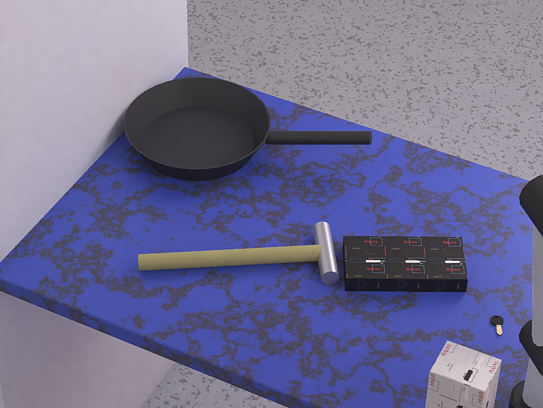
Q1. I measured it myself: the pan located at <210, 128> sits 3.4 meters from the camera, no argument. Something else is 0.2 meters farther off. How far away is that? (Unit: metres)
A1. 3.6 meters

